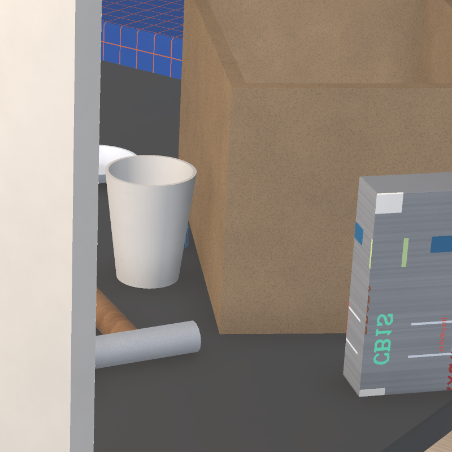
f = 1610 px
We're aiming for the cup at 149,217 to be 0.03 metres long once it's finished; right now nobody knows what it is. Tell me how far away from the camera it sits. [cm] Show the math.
Real size ≈ 12.5 cm
Edges: (150, 155), (150, 288)
Apparent size = 288 − 155 = 133 px
Distance from the camera = focal length × real size ÷ apparent size = 1610 × 12.5 ÷ 133 = 151.3 cm
